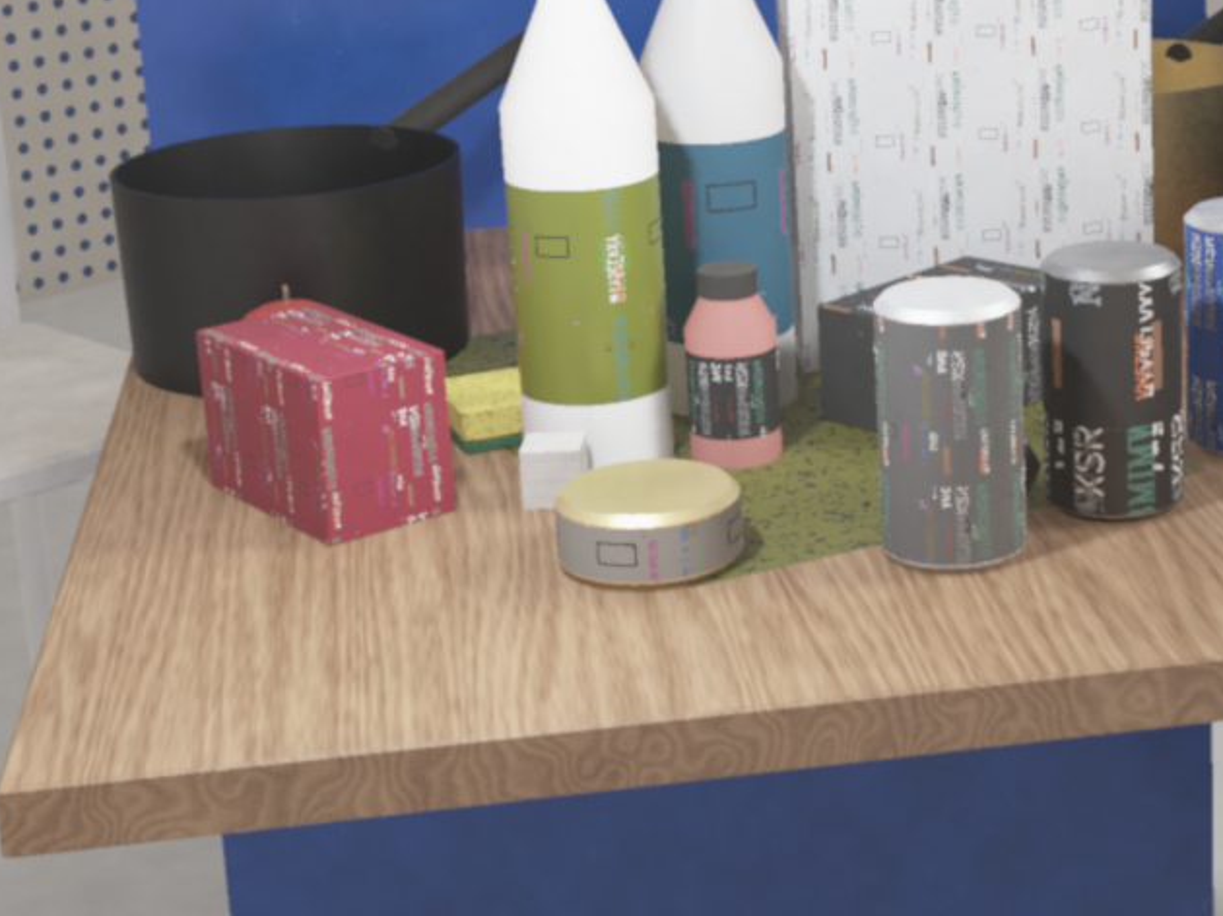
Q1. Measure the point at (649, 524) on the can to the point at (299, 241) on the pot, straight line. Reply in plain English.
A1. Around 381 mm.

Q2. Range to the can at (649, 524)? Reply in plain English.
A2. I'd say 1196 mm.

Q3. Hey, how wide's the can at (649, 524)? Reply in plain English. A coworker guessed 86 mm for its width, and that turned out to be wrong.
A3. Around 83 mm across.

